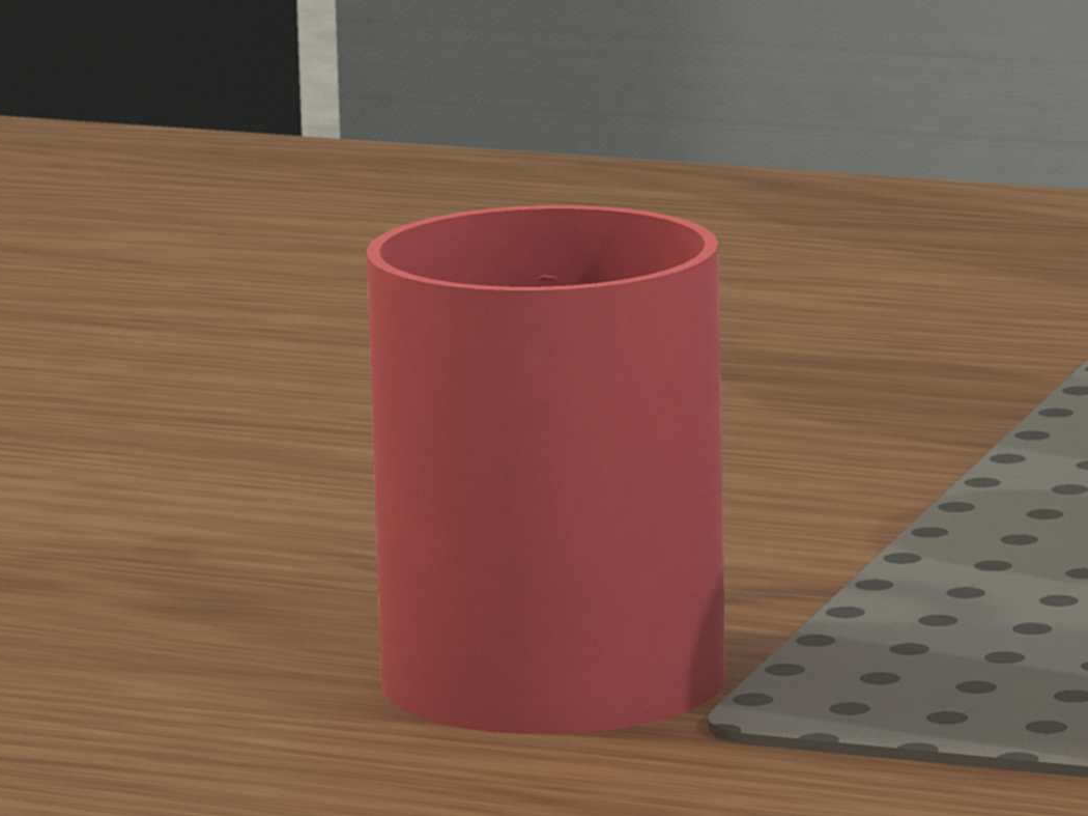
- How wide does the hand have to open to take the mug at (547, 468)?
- 0.08 metres
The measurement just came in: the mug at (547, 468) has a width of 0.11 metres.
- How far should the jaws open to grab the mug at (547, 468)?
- 0.11 metres
